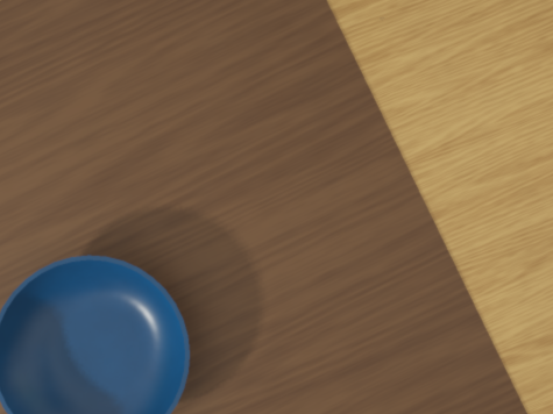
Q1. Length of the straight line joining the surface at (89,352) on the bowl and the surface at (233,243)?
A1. 12.7 cm.

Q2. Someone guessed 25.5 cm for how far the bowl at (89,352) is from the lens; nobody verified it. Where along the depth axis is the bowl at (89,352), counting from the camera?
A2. 43.8 cm.

